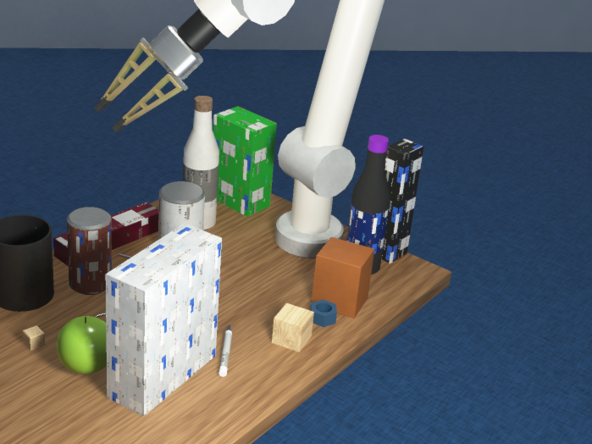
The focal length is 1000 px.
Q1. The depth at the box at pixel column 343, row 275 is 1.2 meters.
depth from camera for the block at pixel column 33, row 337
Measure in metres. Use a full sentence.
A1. The depth of the block at pixel column 33, row 337 is 1.11 meters.

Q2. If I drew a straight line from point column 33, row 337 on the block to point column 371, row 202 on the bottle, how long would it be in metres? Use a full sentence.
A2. Measured in 3D, the distance from point column 33, row 337 on the block to point column 371, row 202 on the bottle is 0.44 meters.

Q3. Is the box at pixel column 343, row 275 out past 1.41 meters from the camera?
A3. No

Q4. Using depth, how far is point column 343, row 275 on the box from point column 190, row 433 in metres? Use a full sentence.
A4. The straight-line distance between point column 343, row 275 on the box and point column 190, row 433 is 0.28 meters.

